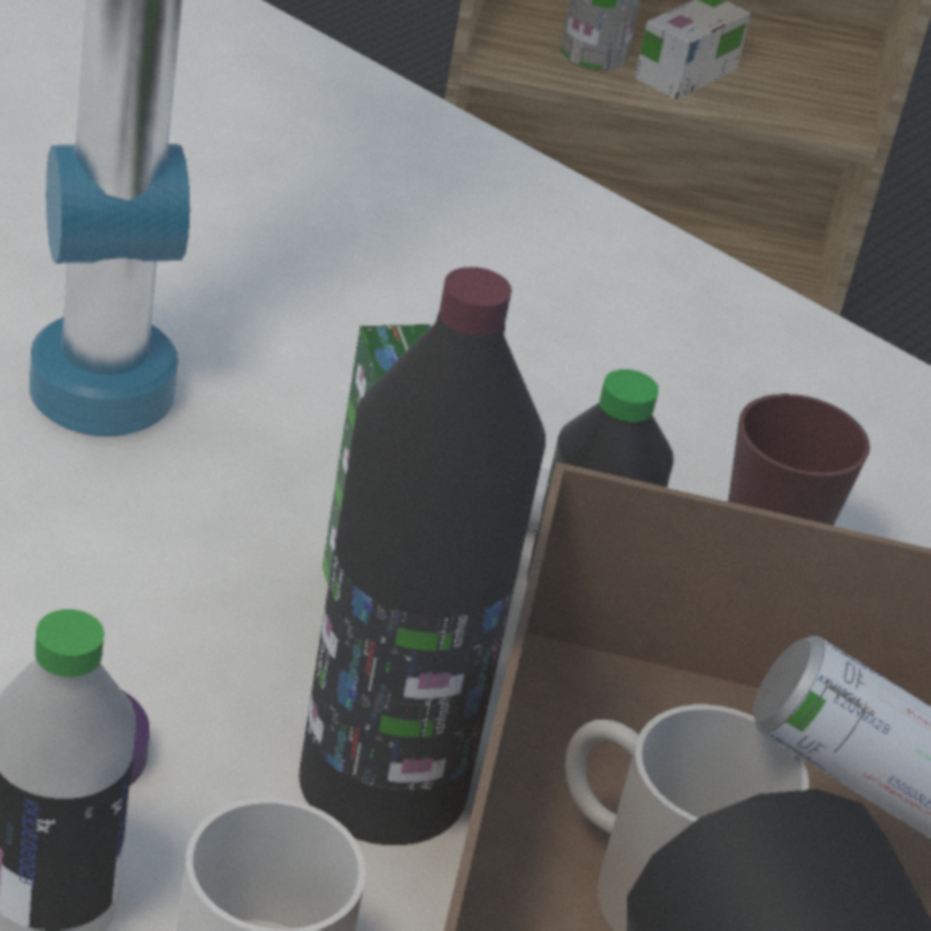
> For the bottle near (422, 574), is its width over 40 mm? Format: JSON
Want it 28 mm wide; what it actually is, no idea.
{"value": true}
